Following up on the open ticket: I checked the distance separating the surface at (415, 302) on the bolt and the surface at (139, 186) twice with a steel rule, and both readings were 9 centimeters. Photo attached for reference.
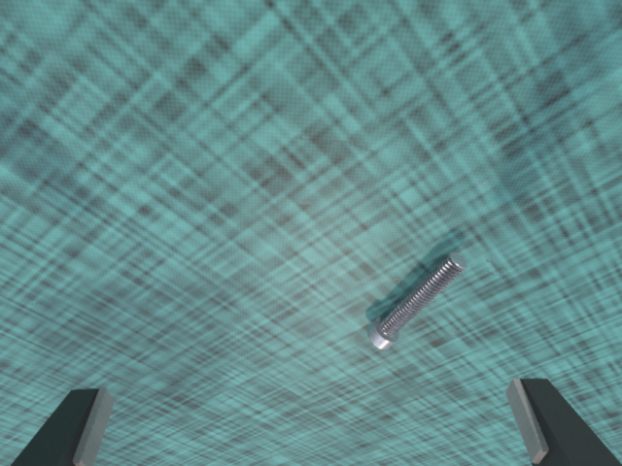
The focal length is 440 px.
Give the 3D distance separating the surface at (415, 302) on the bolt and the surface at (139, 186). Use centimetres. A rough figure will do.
9 centimeters
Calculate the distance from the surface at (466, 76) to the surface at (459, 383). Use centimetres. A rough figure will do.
14 centimeters
